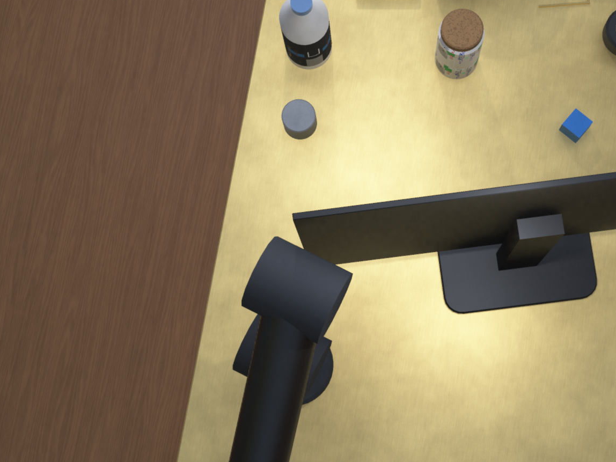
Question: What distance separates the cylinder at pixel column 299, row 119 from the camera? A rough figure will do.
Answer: 1.8 m.

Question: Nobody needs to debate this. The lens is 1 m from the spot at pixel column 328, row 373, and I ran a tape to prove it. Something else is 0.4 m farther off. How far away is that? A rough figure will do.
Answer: 1.4 m.

